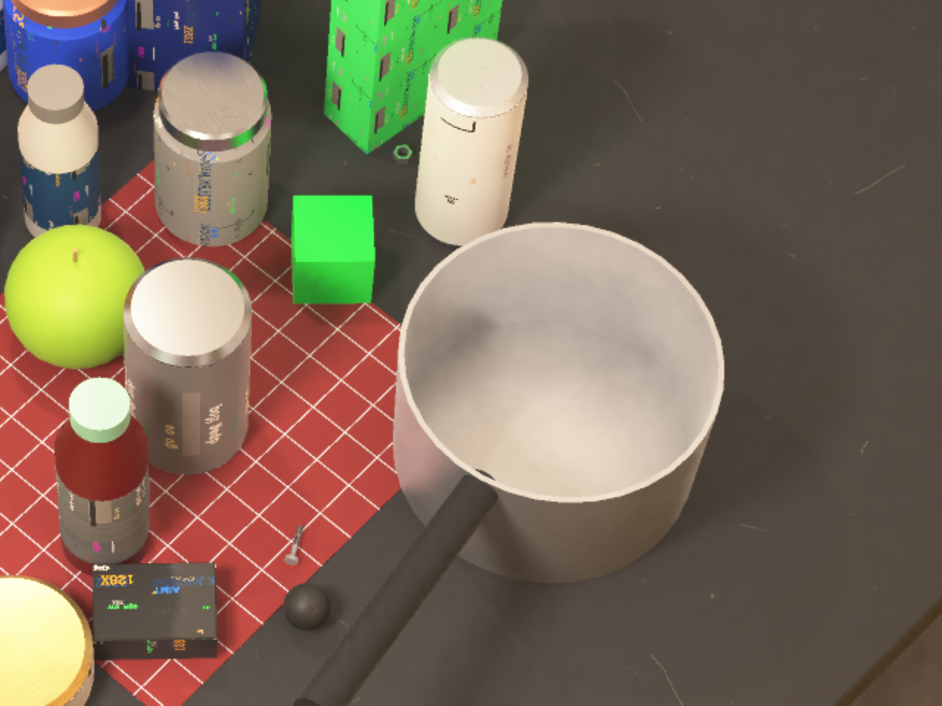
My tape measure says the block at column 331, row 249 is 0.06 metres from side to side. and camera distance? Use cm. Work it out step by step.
Real size ≈ 6.0 cm, as given
Endpoints: (292, 250), (373, 250)
Size in the image = 373 - 292 = 81 px
Focal length ≈ 3190 px
Distance from the camera = focal length × real size / size in the image = 3190 × 6.0 / 81 = 236.3 cm
